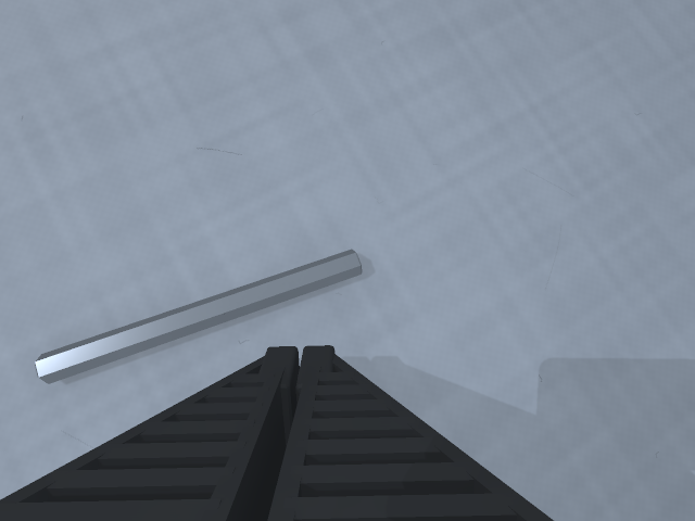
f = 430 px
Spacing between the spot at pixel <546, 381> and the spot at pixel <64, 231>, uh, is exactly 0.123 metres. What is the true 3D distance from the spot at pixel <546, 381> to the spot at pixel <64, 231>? 0.123 metres.
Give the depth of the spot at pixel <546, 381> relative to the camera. 0.107 metres.
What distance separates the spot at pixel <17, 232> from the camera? 0.101 metres.
